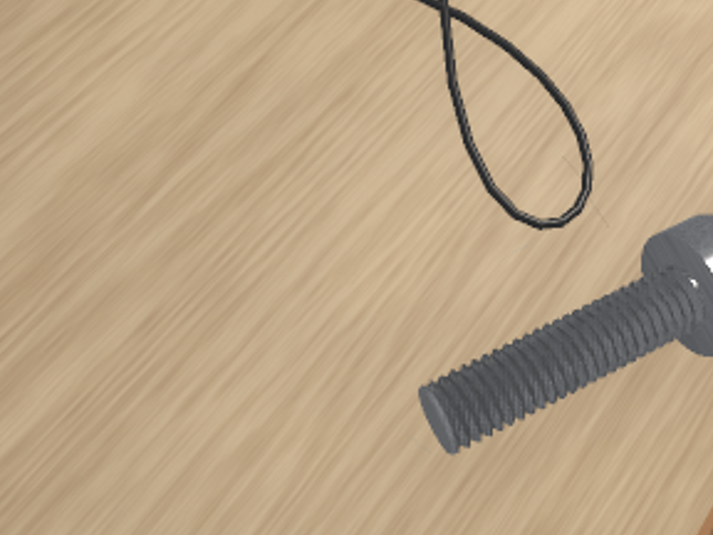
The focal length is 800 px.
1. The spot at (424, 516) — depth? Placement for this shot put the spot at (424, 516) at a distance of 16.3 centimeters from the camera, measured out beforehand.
16.3 centimeters from the camera.
